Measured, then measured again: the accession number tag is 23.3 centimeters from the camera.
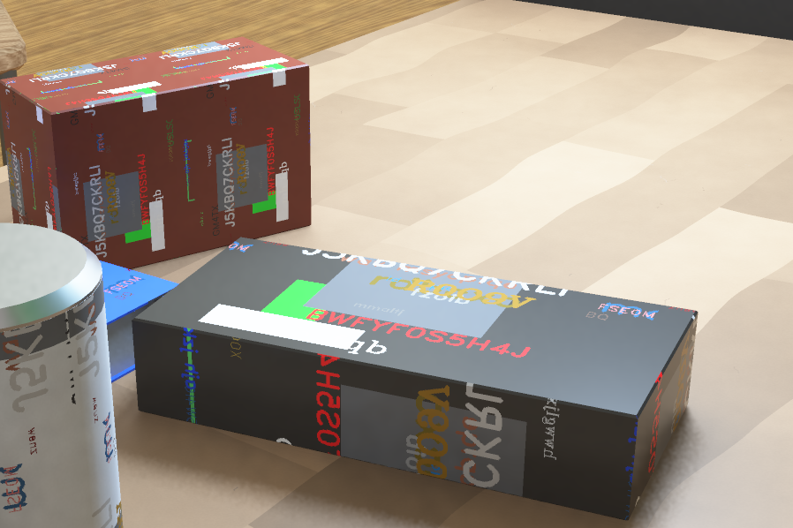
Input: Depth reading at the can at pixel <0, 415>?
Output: 40.8 centimeters.
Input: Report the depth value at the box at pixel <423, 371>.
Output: 51.1 centimeters.
